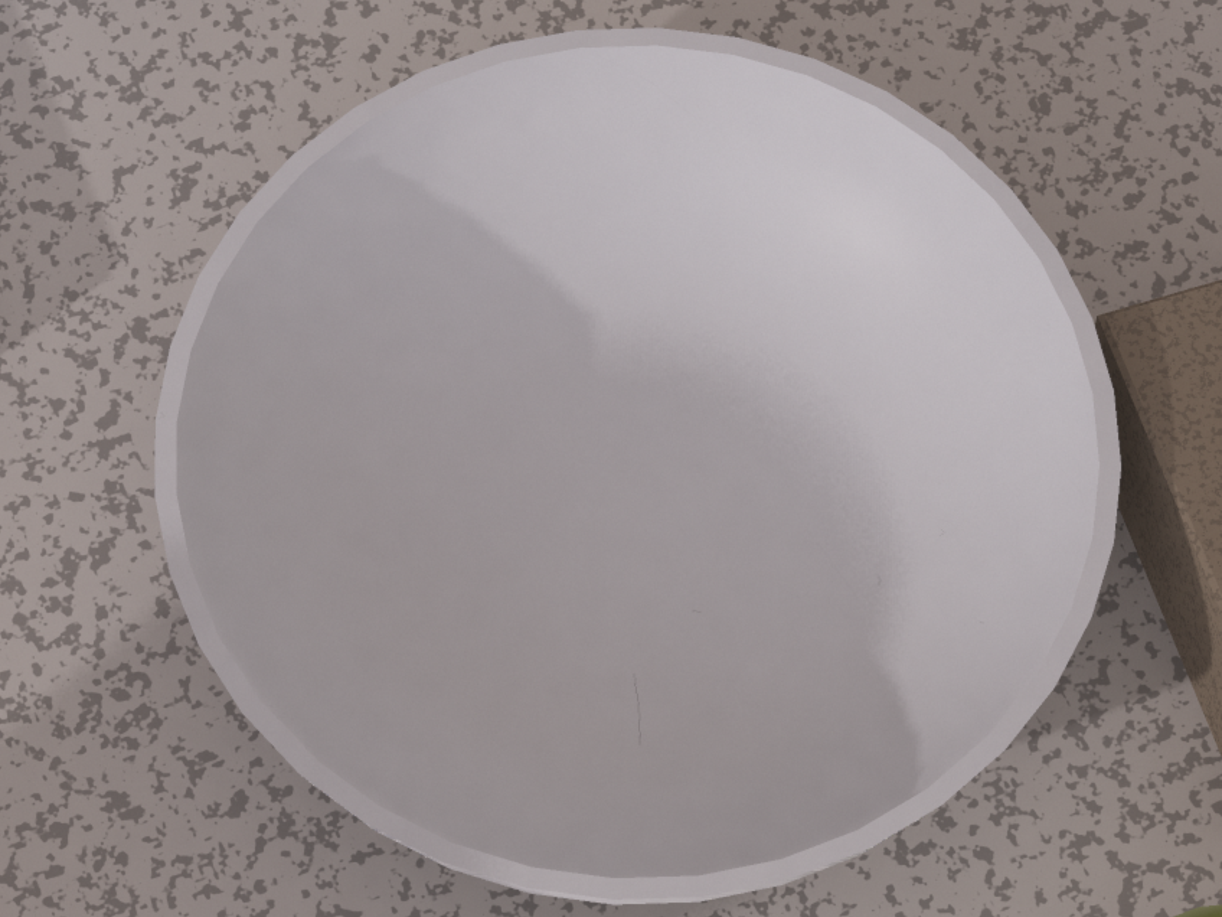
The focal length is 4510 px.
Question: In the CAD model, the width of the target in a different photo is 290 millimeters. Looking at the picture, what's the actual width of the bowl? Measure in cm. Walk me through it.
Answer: Distance ≈ 62.7 cm
Opposite edges: (156, 465), (1120, 465)
Size in pixels = 1120 - 156 = 964 px
Real size = distance × size in pixels / focal length = 62.7 × 964 / 4510 = 13.4 cm
